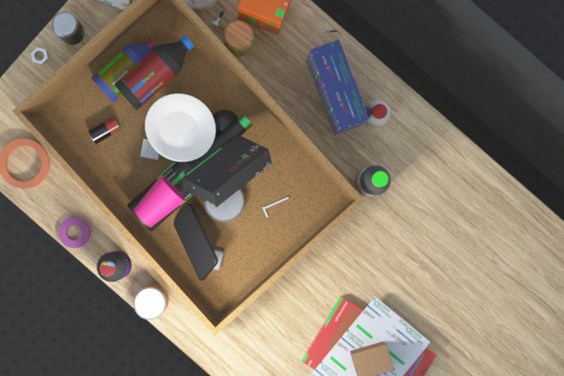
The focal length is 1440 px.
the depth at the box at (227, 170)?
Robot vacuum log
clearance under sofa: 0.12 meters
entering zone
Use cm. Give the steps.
Physical size ≈ 16.7 cm
Opposite edges: (195, 195), (259, 145)
Size in the image = sqrt((259 - 195)^2 + (195 - 145)^2) = 81 px
Depth = focal length * physical size / size in the image = 1440 * 16.7 / 81 = 296.9 cm
